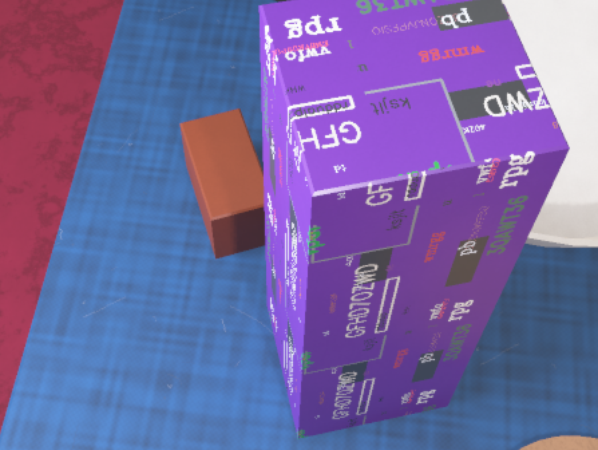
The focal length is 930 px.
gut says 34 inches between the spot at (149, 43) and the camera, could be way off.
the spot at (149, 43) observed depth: 19.9 inches
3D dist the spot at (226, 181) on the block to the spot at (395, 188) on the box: 7.6 inches
